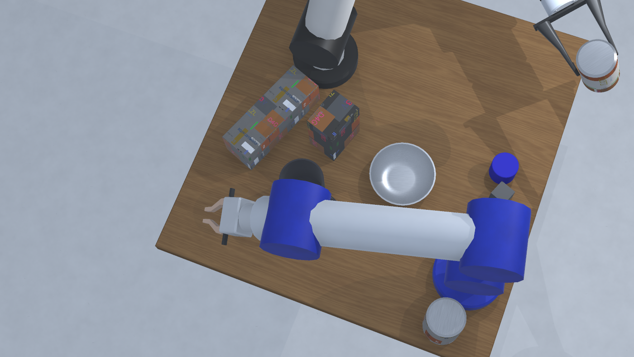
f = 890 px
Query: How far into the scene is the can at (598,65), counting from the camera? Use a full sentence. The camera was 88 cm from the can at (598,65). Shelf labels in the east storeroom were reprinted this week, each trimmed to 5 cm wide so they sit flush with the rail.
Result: Seen from the camera, the can at (598,65) lies at a depth of 88 cm.
